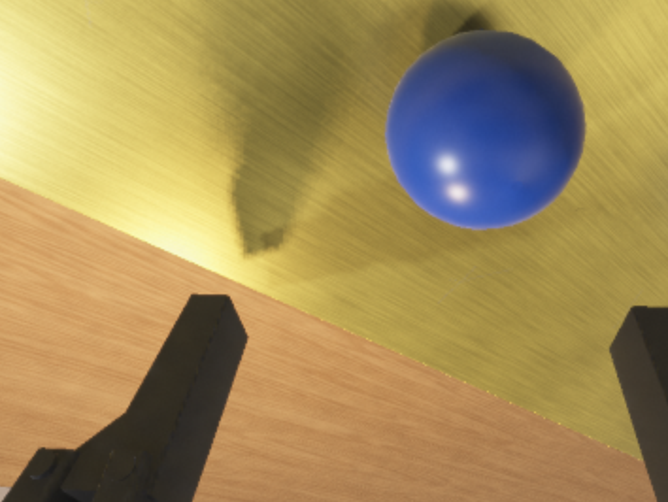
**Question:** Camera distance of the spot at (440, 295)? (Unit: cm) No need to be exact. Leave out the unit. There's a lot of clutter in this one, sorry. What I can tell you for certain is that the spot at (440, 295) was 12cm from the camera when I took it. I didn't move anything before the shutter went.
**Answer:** 12

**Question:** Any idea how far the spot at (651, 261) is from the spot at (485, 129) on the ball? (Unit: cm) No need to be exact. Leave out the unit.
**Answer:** 9

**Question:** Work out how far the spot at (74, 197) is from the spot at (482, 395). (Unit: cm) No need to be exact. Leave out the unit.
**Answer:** 133

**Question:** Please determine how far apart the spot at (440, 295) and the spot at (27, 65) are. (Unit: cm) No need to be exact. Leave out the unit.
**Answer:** 10

